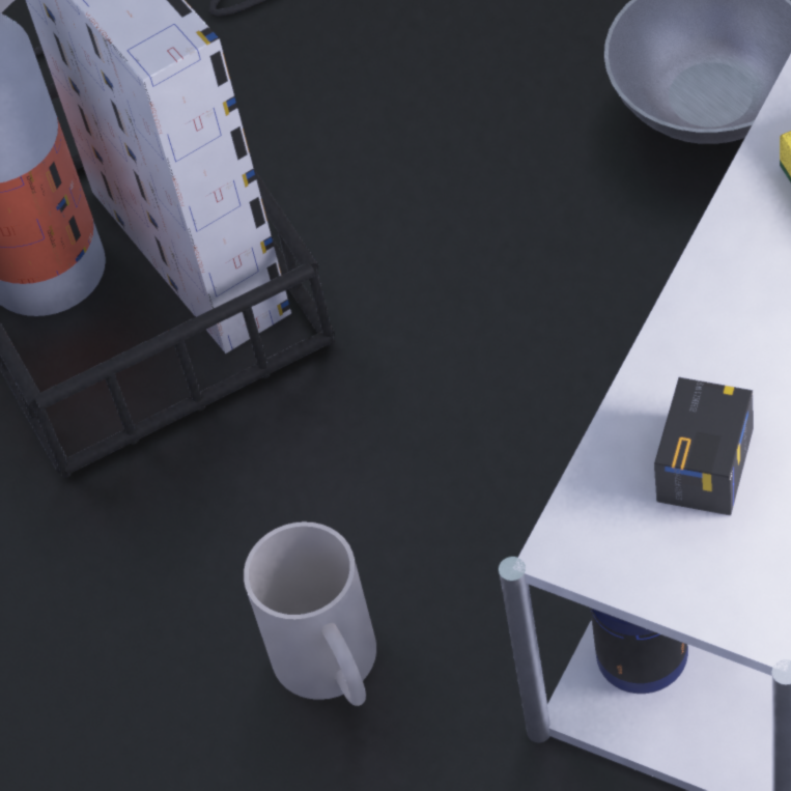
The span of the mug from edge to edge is 0.07 m.
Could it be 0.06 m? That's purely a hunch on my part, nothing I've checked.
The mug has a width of 0.07 m.
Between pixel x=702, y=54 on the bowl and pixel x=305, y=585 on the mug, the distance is 0.55 m.
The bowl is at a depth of 2.02 m.
